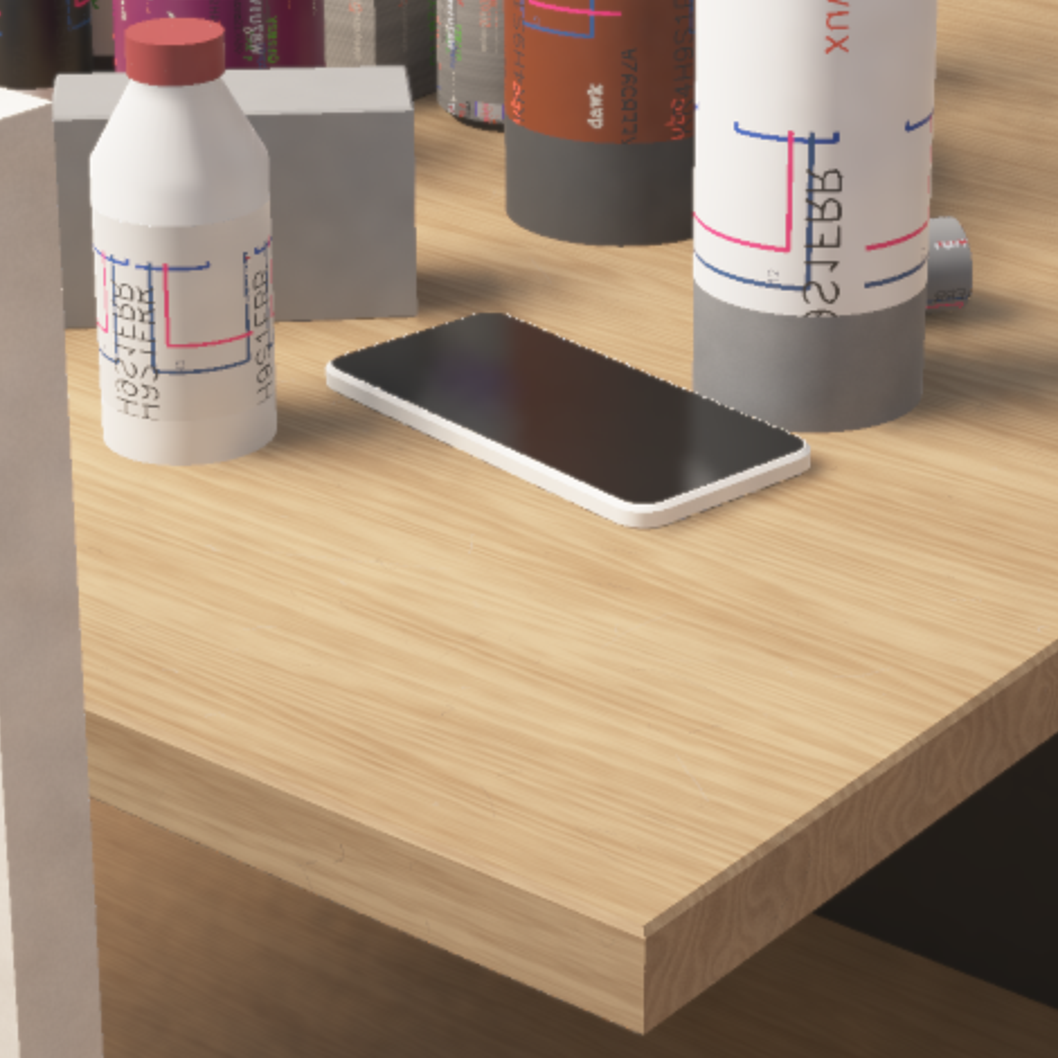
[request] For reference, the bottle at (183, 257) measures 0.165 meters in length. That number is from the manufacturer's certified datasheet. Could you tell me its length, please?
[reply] 0.165 meters
